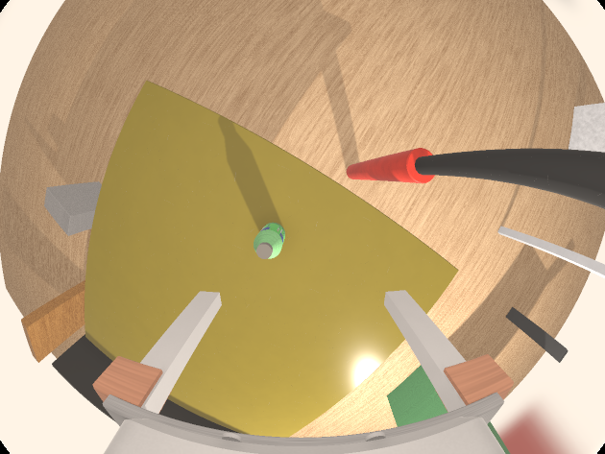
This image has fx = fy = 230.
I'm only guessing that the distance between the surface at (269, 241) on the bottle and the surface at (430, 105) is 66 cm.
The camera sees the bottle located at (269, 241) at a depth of 44.5 cm.
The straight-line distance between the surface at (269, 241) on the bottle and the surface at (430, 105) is 144.1 cm.
